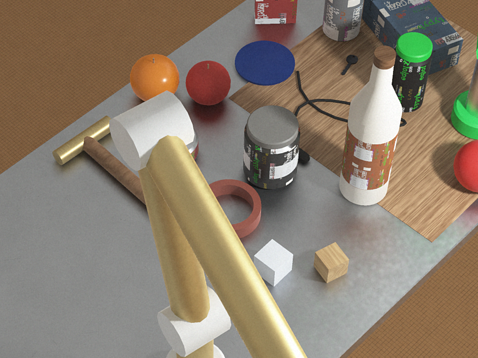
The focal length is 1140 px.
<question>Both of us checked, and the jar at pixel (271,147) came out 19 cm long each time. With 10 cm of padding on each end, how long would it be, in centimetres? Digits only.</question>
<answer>39</answer>
